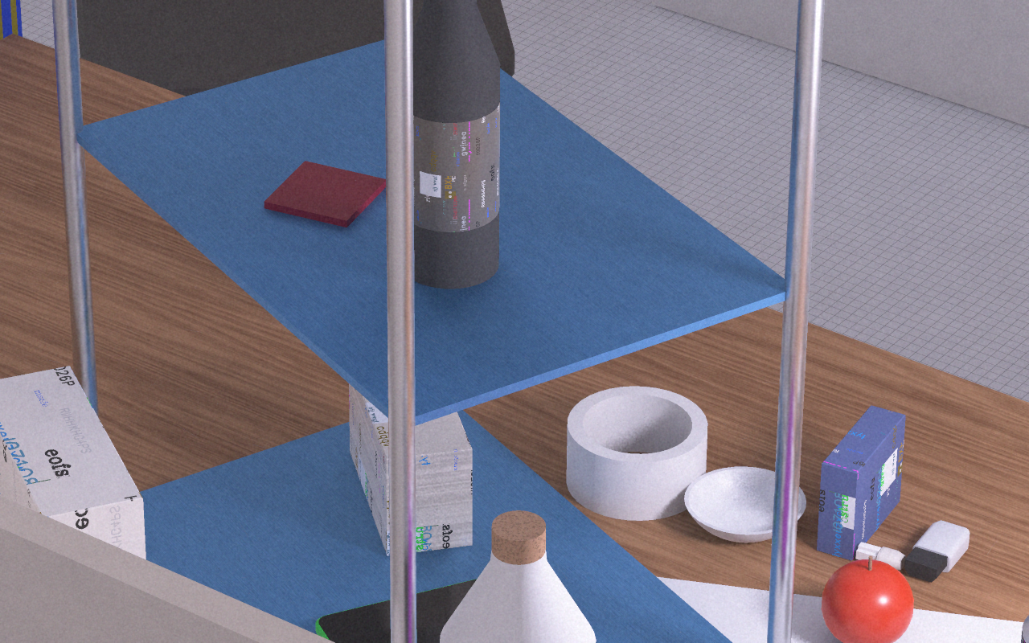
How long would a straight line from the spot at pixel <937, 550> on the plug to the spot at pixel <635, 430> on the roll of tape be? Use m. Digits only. 0.25
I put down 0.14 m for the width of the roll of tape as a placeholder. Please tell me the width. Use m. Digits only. 0.1
